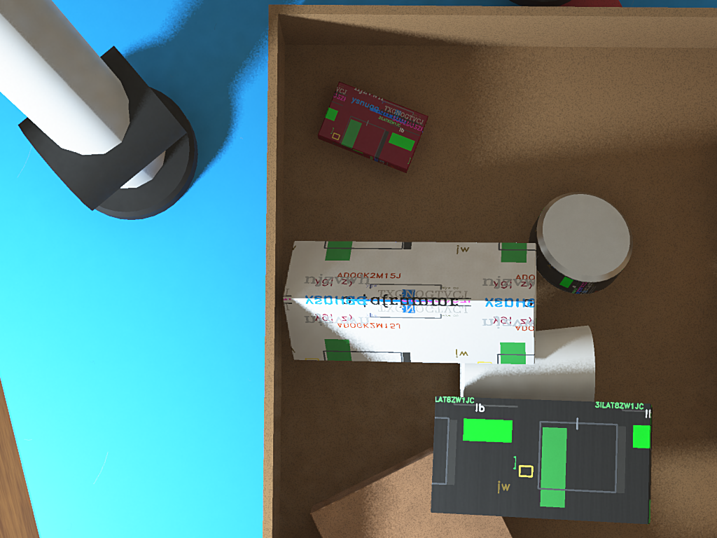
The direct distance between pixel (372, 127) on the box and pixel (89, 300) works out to 293 millimeters.
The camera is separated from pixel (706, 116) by 1296 millimeters.
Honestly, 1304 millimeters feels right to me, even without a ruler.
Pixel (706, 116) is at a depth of 1296 millimeters.
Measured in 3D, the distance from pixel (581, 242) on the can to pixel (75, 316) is 446 millimeters.
